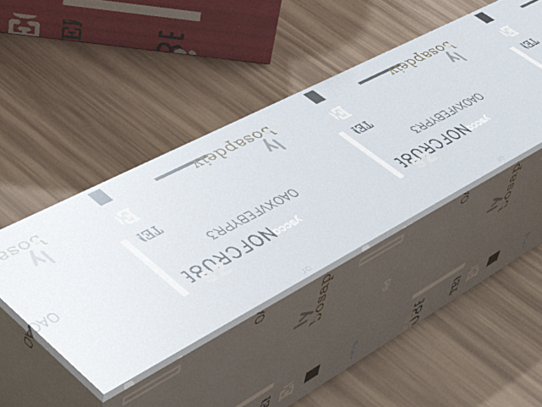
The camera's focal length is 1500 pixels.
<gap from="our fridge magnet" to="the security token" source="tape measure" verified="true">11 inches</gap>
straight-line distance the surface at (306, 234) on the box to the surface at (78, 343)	2.1 inches
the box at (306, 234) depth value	11.2 inches
